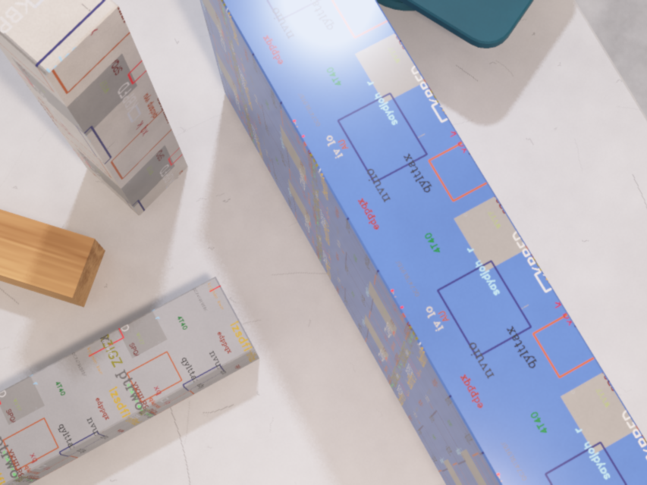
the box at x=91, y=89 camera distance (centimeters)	48
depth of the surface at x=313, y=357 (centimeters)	62
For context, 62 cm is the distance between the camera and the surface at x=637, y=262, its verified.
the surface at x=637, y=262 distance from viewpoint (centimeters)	62
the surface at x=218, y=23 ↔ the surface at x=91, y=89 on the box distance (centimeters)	7
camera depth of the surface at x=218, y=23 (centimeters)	51
